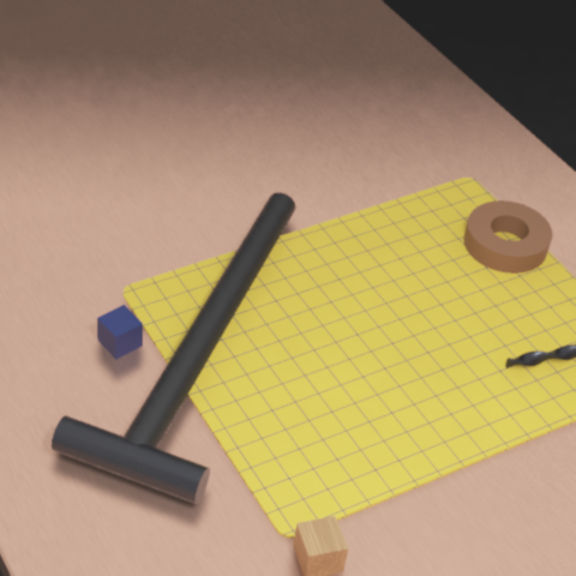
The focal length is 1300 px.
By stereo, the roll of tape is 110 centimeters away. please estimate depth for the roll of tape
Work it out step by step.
Distance ≈ 110.0 cm (as stated)
Answer: 110.0 cm
